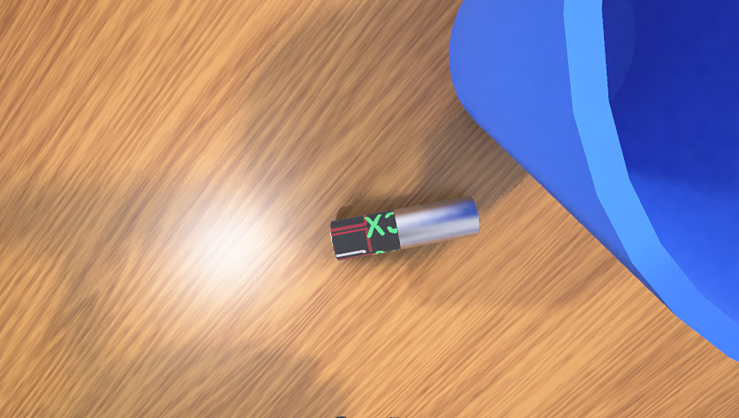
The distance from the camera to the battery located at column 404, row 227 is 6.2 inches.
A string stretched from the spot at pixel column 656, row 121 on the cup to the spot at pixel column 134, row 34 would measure 7.1 inches.
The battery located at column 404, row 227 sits 6.2 inches from the camera.
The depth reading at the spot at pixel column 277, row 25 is 6 inches.
